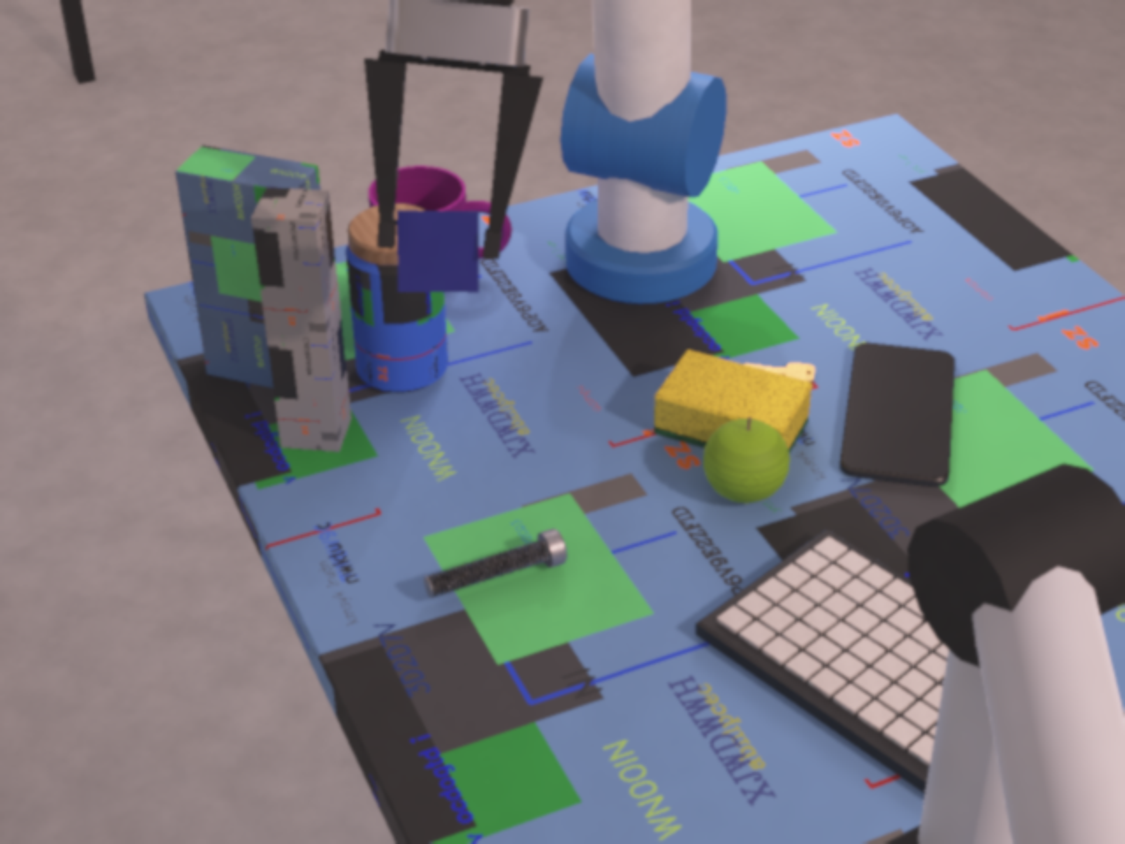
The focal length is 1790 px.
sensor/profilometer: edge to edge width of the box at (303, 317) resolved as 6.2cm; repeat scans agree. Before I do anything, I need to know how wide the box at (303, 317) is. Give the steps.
Physical span = 6.2 cm, as given
No estimate is needed, so the answer is 6.2 cm.
